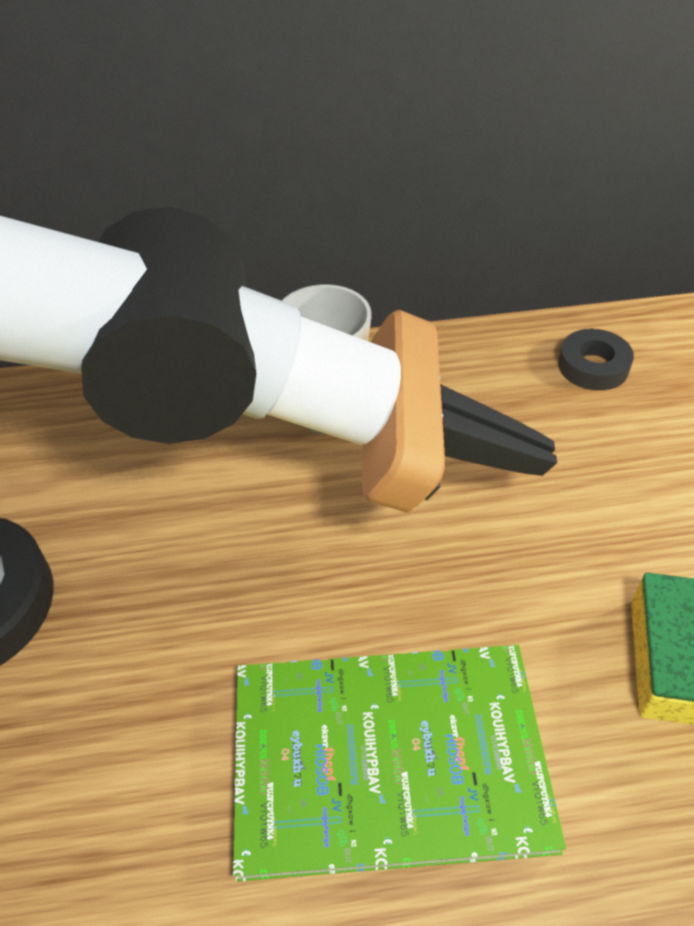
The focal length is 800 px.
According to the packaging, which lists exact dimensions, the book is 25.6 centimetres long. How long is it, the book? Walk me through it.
Real size = 25.6 cm, as given
No estimate is needed, so the answer is 25.6 cm.
